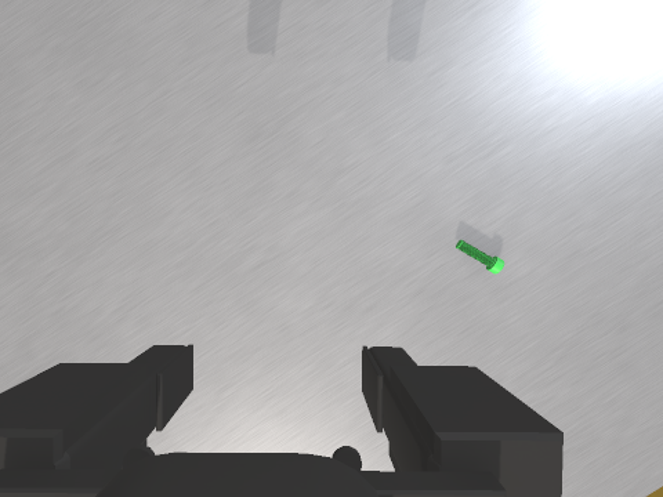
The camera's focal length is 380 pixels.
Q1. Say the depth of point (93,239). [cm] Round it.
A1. Estimated at 22 centimetres.

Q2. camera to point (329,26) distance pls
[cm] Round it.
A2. Depth: 22 centimetres.

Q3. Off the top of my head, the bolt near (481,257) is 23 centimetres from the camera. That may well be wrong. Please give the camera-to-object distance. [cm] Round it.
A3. That's 22 centimetres.

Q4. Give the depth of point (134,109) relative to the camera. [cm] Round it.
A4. Point (134,109) sits about 22 centimetres away.

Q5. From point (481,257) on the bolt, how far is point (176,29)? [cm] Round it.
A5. Around 22 centimetres.

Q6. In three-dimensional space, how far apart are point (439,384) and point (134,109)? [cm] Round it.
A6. I get 22 centimetres.

